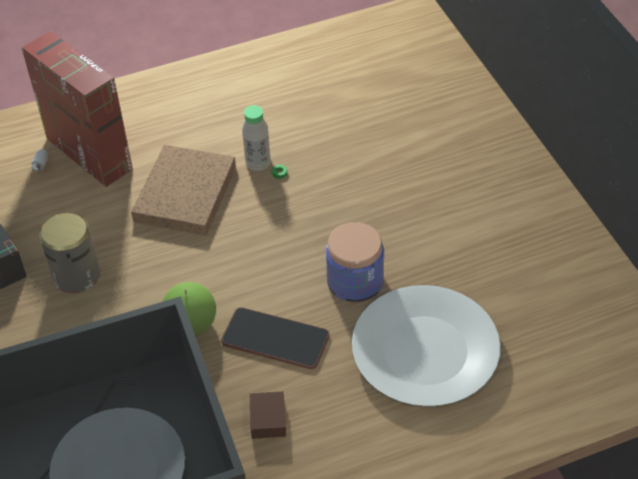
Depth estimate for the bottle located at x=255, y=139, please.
Roughly 196 centimeters from the viewpoint.
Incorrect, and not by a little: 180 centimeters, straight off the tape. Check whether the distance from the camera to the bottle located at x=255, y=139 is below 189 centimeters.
yes
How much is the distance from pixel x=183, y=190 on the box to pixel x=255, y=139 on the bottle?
I get 13 centimeters.
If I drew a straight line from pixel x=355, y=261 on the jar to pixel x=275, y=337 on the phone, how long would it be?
15 centimeters
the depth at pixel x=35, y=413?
157 centimeters from the camera.
